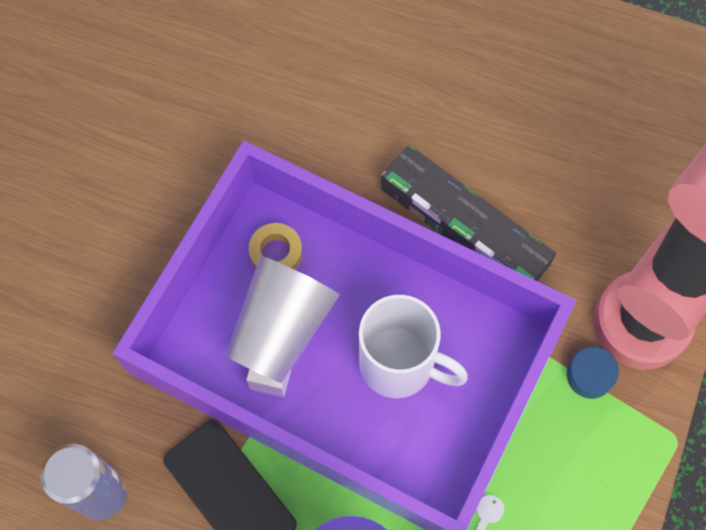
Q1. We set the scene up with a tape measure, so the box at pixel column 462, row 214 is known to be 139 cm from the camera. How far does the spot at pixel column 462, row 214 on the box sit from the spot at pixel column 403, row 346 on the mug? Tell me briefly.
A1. 18 cm

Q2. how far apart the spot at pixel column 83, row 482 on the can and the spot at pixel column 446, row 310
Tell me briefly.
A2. 49 cm

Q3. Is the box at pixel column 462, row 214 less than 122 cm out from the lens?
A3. no

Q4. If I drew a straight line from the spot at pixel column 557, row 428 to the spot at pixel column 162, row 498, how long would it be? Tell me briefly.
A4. Straight line: 48 cm.

